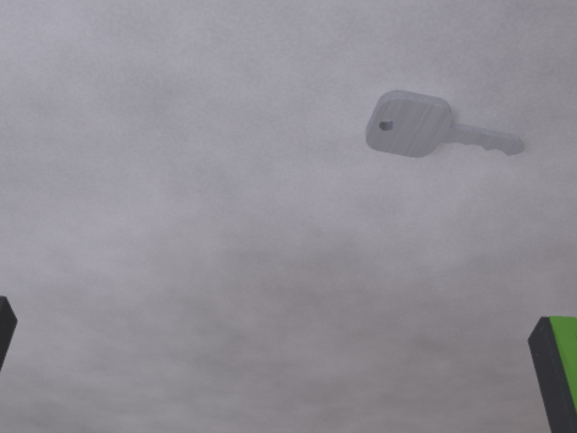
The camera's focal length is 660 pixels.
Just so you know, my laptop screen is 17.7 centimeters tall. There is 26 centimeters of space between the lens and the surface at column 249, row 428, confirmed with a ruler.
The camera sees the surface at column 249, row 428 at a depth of 26 centimeters.
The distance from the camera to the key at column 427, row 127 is 12.5 centimeters.
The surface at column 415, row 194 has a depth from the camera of 14.4 centimeters.
